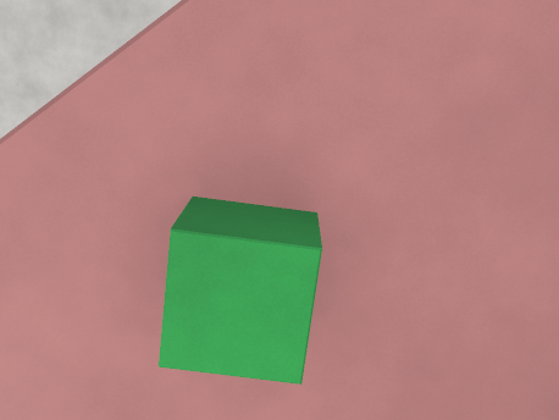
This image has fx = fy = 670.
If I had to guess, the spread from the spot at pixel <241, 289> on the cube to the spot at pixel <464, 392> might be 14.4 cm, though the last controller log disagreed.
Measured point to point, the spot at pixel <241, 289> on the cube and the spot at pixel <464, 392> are 12.6 cm apart.
